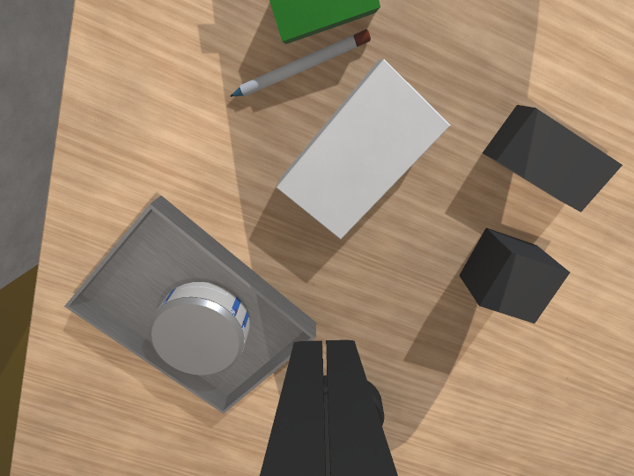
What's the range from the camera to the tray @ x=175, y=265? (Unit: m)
0.348
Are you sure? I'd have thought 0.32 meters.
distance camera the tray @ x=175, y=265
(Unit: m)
0.348
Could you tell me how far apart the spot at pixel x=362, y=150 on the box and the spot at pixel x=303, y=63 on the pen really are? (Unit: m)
0.075
